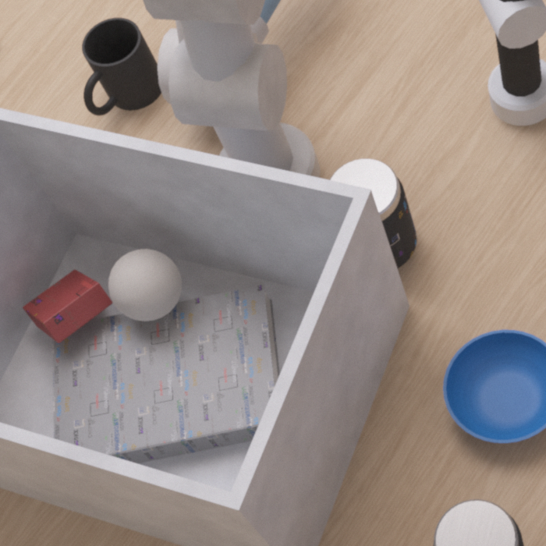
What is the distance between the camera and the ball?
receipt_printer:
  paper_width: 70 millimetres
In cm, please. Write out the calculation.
Real span ≈ 7.0 cm
Endpoints: (108, 285), (181, 285)
Span in pixels = 181 - 108 = 73 px
Focal length ≈ 1230 px
Depth = focal length × real span / span in pixels = 1230 × 7.0 / 73 = 117.9 cm
